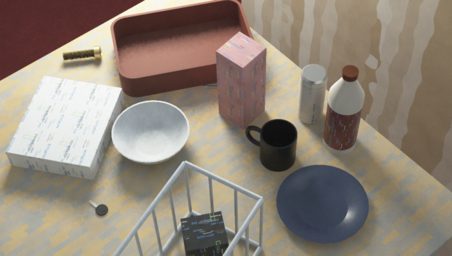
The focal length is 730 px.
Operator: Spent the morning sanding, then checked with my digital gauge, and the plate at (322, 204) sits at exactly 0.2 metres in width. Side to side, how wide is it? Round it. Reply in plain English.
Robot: The true width of the plate at (322, 204) is 0.2 metres.
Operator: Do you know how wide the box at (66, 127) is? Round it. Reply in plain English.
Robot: For the box at (66, 127), the width is 0.2 metres.
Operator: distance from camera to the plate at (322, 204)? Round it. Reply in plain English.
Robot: Along the camera's viewing axis, the plate at (322, 204) is 1.6 metres out.
